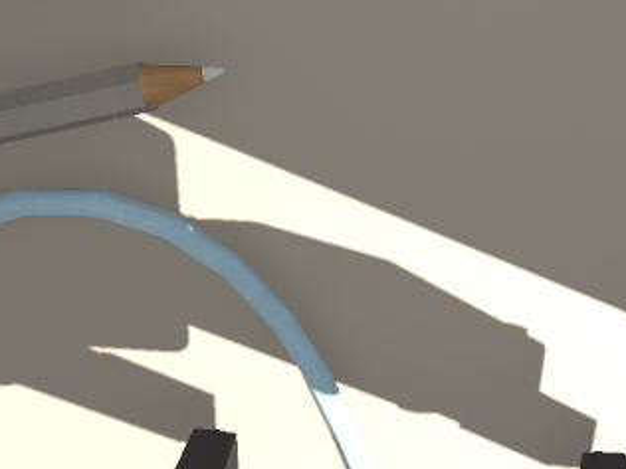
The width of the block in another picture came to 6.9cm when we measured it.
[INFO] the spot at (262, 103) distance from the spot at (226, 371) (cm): 5.2
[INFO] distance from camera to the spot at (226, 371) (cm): 15.9
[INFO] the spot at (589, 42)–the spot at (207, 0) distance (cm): 5.6
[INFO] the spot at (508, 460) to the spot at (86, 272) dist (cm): 8.3
